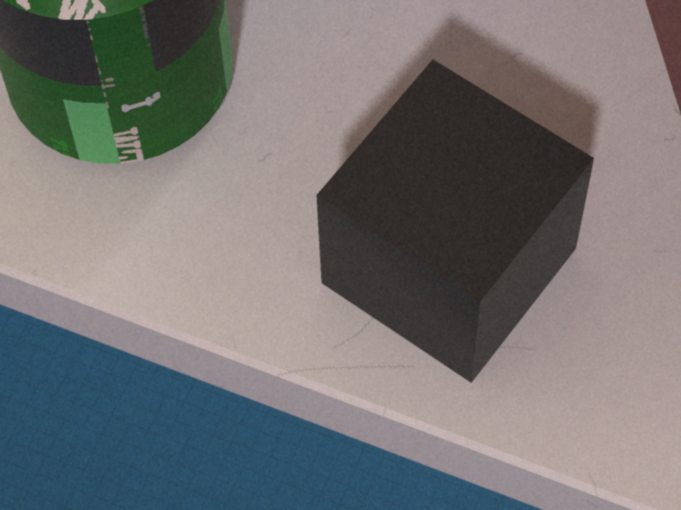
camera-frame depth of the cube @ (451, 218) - 0.529 meters
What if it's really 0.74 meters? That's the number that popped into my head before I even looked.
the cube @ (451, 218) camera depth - 0.529 meters
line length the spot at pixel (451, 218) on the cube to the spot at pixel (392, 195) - 0.018 meters
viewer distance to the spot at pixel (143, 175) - 0.6 meters
